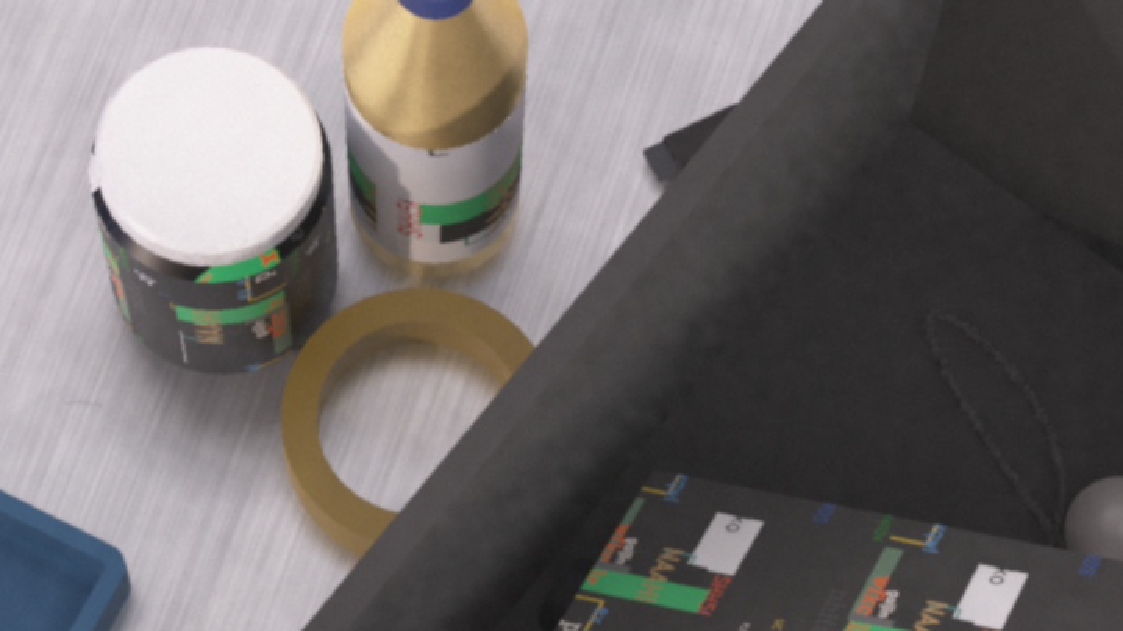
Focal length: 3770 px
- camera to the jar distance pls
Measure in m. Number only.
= 1.31
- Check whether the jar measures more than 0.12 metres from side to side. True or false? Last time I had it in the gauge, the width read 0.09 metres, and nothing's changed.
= false
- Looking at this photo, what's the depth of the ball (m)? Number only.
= 1.48
